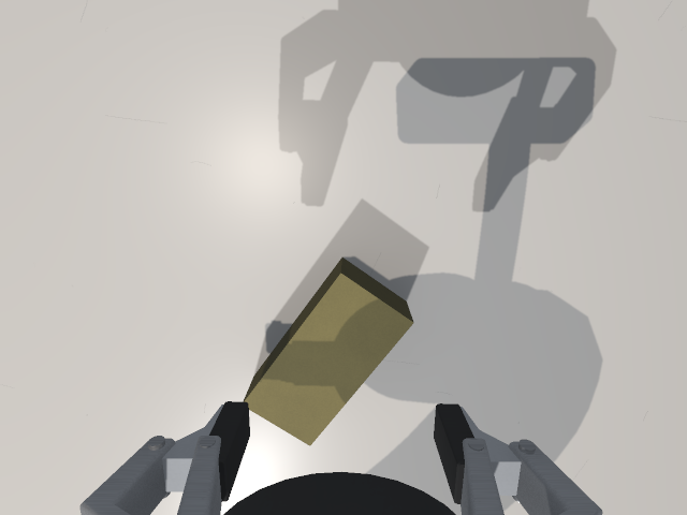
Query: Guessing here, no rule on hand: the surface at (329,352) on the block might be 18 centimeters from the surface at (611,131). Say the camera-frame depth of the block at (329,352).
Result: 17.6 centimeters.
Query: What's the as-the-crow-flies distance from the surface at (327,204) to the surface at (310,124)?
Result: Approximately 3.5 centimeters.
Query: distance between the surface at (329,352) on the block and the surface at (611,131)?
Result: 15.6 centimeters
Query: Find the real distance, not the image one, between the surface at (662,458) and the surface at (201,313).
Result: Estimated: 26.1 centimeters.
